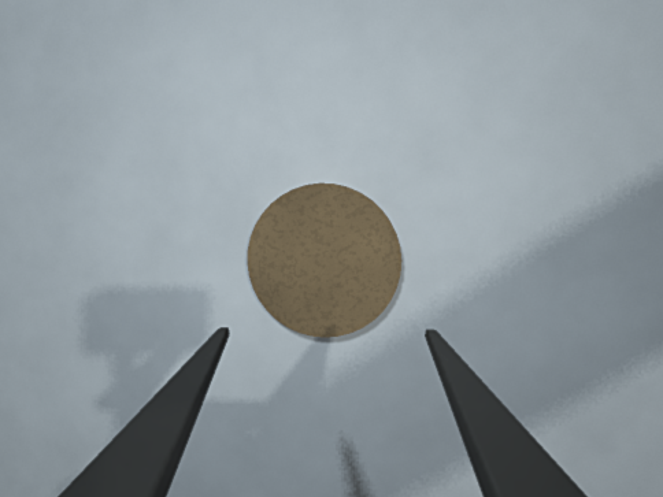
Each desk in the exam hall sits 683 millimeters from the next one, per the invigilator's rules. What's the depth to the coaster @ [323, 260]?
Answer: About 183 millimeters
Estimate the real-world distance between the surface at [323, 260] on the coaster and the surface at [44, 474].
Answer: About 268 millimeters
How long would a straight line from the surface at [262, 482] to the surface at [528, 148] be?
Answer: About 274 millimeters
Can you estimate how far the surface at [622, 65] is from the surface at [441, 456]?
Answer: About 252 millimeters
